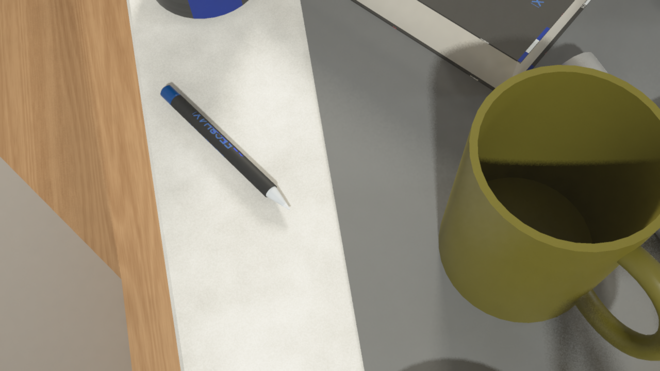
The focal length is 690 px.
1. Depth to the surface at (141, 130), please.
Somewhere near 137.5 cm.
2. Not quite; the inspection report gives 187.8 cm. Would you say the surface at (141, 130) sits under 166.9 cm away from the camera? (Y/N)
N
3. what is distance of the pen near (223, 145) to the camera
Depth: 47.9 cm.
